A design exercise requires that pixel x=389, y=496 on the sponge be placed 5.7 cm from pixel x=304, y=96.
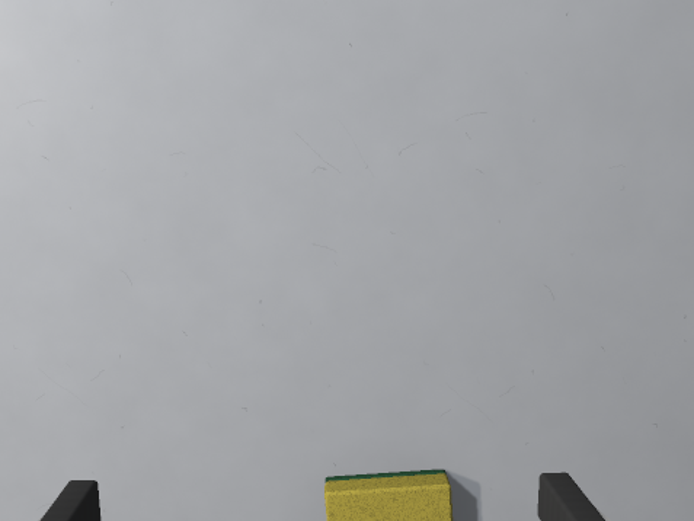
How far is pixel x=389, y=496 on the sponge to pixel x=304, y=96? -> 30 cm
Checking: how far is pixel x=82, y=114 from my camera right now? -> 42.7 cm
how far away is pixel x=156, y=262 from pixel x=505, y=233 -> 25.9 cm
